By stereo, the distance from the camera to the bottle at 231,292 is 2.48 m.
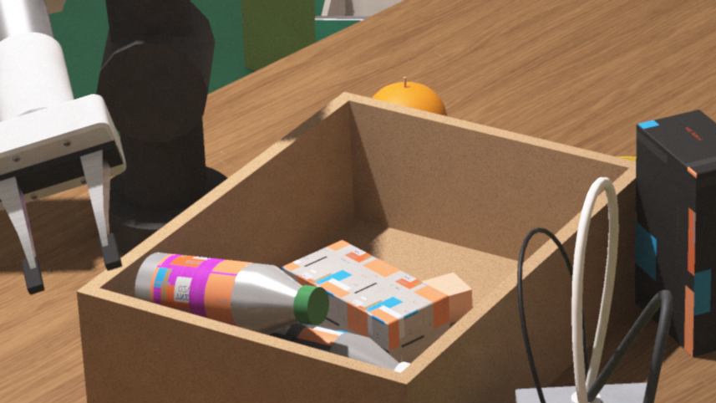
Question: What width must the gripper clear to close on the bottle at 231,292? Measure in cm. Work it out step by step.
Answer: Distance from the camera ~ 248.0 cm (your figure)
Edge pixels: (224, 322), (241, 261)
Size in the image = sqrt((241 - 224)**2 + (322 - 261)**2) = 63 px
Focal length ~ 3200 px
Actual size = distance from the camera * size in the image / focal length = 248.0 * 63 / 3200 = 4.9 cm
